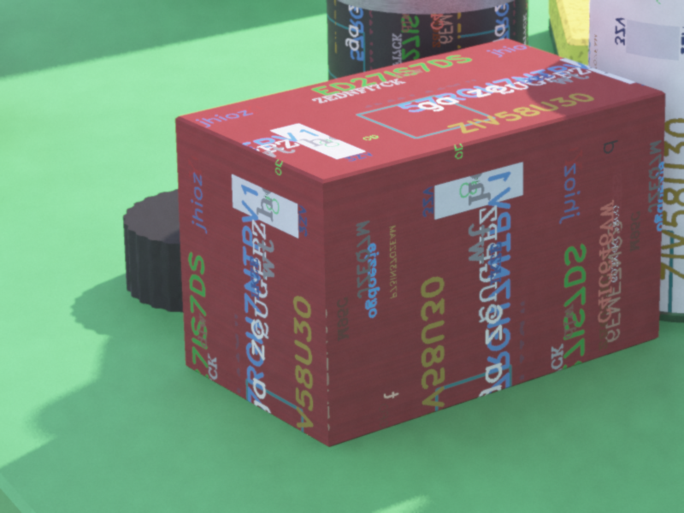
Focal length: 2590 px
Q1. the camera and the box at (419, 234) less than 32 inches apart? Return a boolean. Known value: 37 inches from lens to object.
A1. False

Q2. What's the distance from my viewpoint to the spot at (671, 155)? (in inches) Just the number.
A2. 40.1

